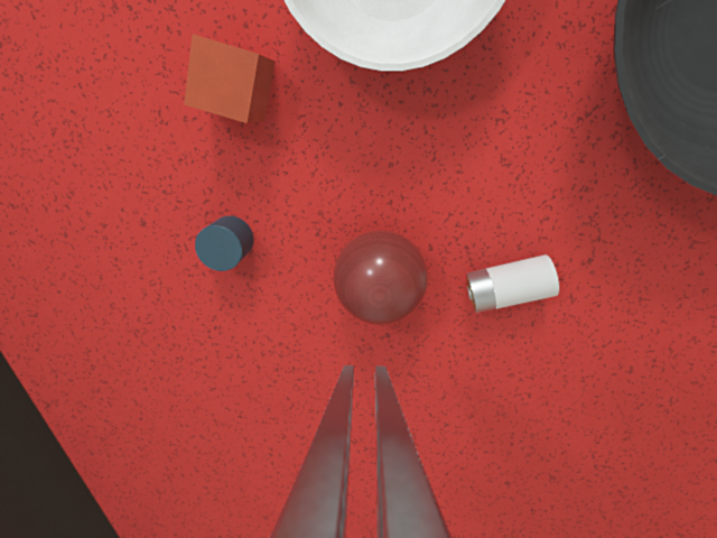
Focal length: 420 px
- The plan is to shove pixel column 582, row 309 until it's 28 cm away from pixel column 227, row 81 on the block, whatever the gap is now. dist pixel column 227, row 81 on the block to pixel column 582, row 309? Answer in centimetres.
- 25.8 cm
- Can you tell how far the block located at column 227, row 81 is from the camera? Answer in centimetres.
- 21.3 cm
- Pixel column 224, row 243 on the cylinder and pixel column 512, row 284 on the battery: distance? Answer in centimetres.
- 17.5 cm
